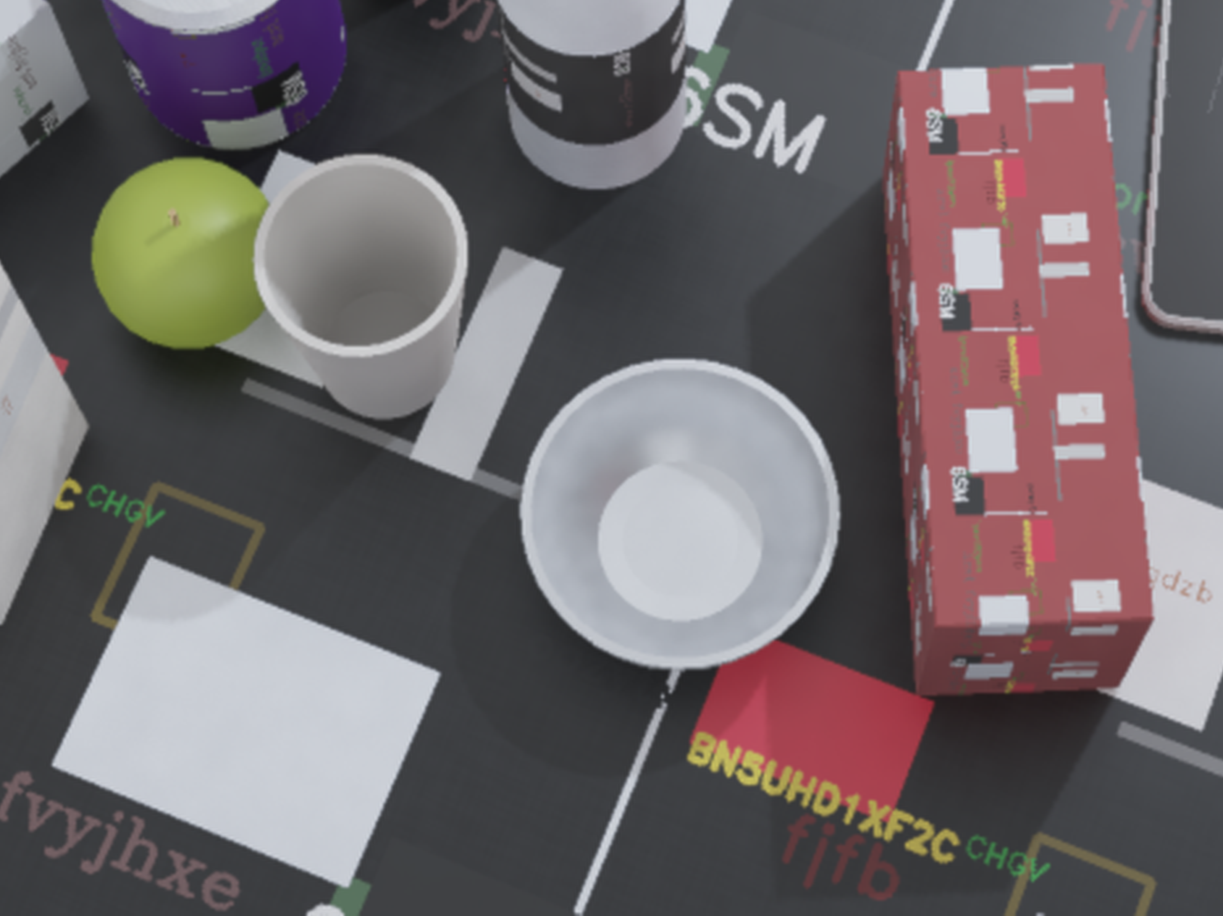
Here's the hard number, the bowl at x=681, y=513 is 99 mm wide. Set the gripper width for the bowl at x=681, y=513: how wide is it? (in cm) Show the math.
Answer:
Physical size = 9.9 cm (your figure)
So the width is 9.9 cm.
